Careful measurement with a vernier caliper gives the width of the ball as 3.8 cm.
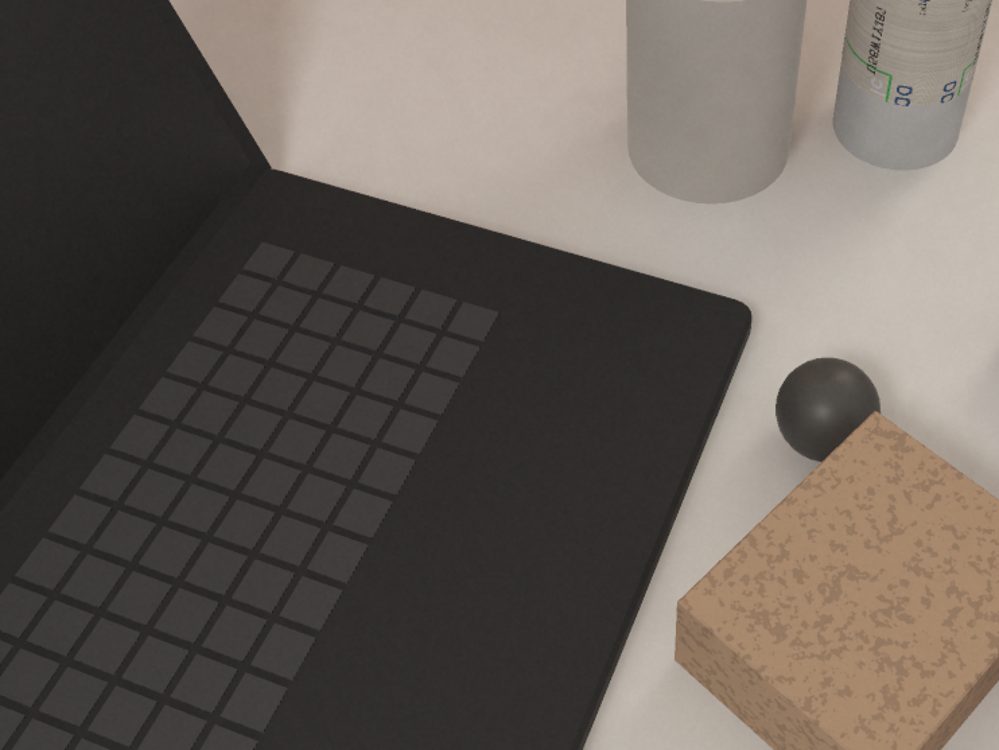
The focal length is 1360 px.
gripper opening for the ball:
3.8 cm
